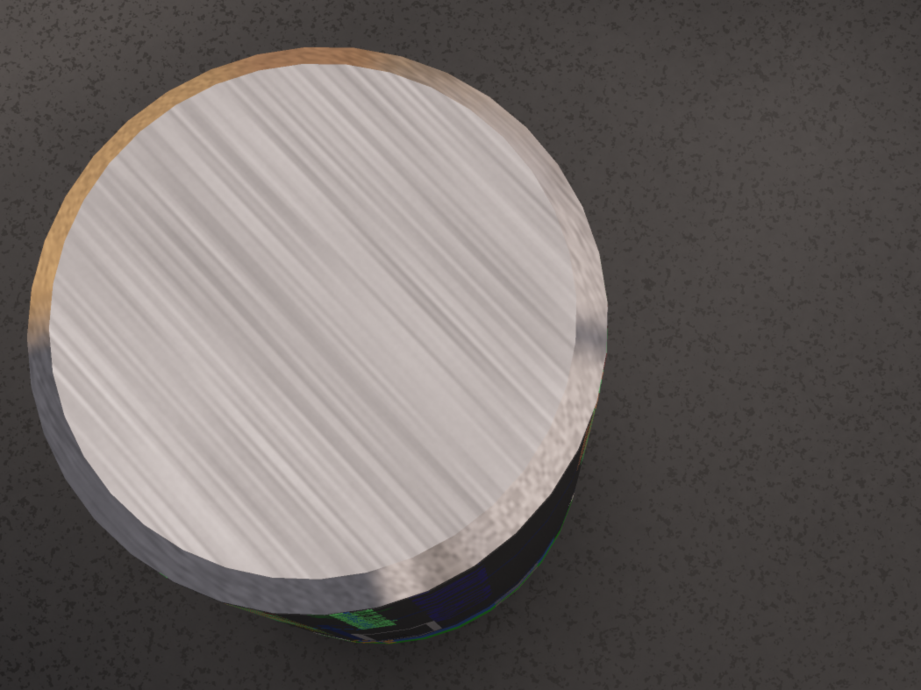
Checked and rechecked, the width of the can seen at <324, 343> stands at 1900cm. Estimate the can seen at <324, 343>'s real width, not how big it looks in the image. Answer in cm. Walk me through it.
1900cm can't be right, so I'll go by the picture.
Depth: about 20.1 cm
Endpoints: (41, 257), (594, 409)
Size in the image = sqrt((594 - 41)^2 + (409 - 257)^2) = 574 px
Focal length: about 1600 px
True size = depth * size in the image / focal length = 20.1 * 574 / 1600 = 7.2 cm
